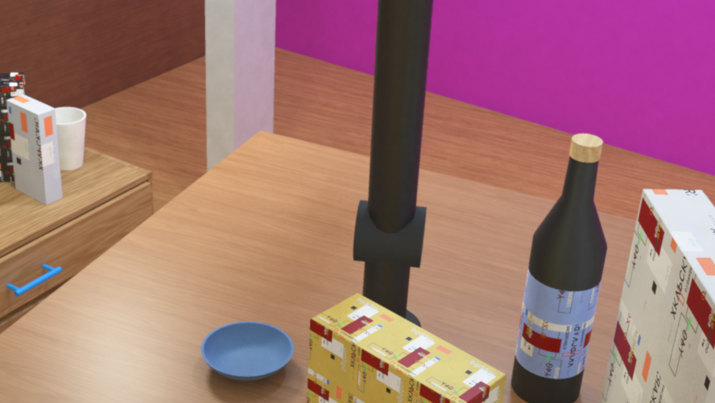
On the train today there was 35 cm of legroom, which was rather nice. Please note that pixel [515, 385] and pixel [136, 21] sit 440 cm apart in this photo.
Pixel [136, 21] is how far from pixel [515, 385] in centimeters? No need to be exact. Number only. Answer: 440
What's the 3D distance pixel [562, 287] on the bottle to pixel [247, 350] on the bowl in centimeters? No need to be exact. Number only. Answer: 50
